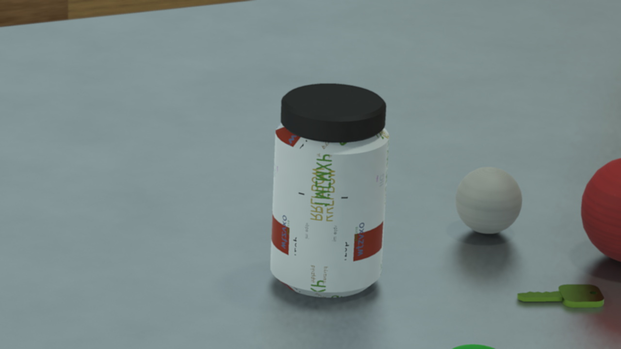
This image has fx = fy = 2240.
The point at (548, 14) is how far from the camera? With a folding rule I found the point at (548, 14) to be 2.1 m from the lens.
2.1 m

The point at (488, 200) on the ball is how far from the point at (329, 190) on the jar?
About 0.17 m

